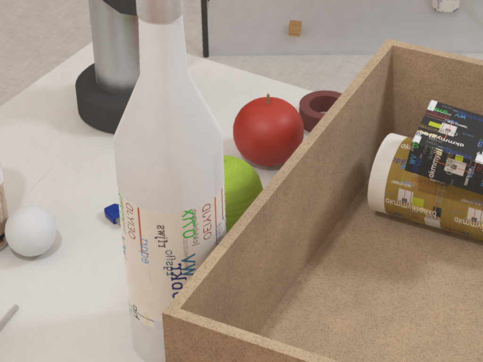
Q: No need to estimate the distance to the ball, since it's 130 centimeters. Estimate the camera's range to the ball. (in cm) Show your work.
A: Depth = 130.0 cm (from the question)
No estimate is needed, so the answer is 130.0 cm.
